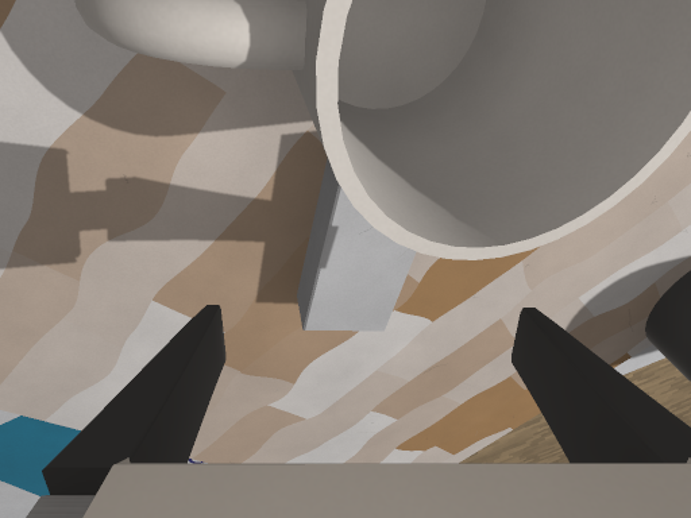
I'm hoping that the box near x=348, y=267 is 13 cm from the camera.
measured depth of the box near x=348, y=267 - 15.9 cm
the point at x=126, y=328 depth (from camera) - 18.5 cm
